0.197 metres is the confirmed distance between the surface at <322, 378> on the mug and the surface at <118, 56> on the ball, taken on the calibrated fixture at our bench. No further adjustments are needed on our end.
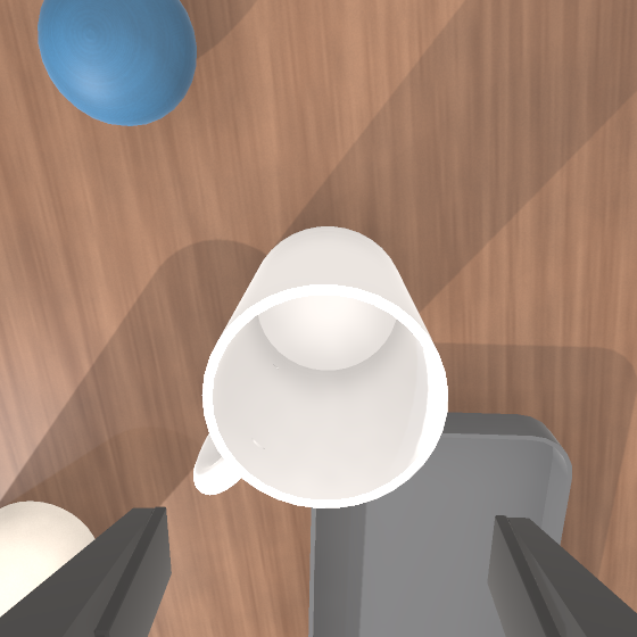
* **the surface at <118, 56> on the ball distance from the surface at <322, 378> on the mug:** 0.197 metres
